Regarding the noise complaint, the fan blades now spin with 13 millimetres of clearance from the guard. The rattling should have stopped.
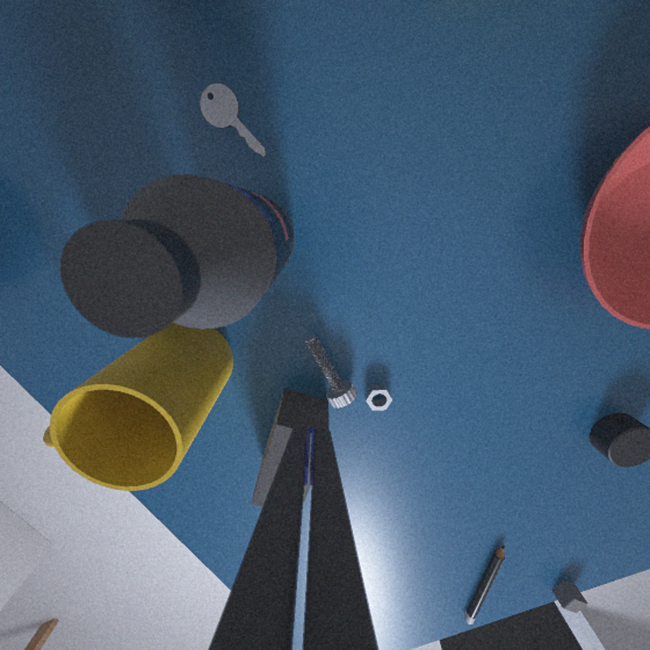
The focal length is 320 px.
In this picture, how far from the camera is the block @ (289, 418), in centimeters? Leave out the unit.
23.4
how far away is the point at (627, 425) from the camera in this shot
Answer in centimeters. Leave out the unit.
26.4
